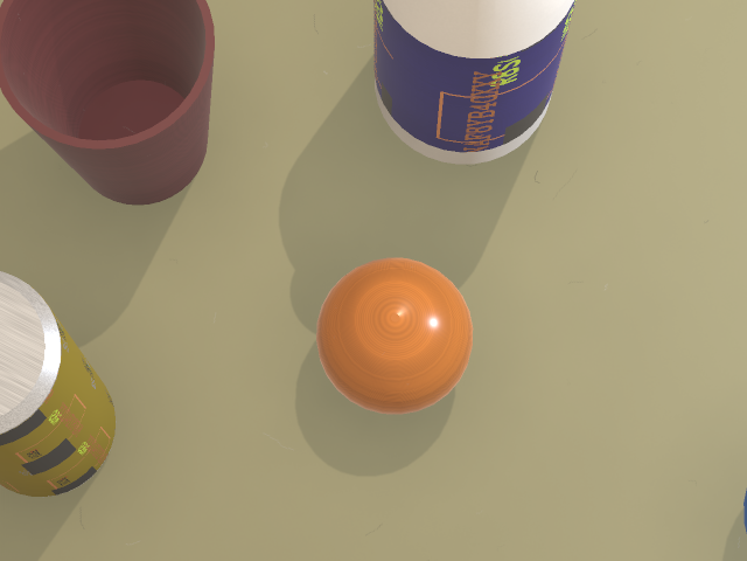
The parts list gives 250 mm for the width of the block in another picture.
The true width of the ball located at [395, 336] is 55 mm.
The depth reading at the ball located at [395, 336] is 660 mm.
